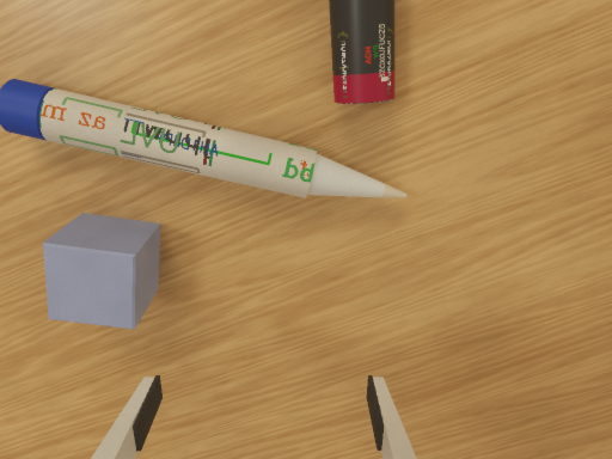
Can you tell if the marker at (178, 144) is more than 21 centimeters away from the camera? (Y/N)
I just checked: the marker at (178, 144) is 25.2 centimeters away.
Y
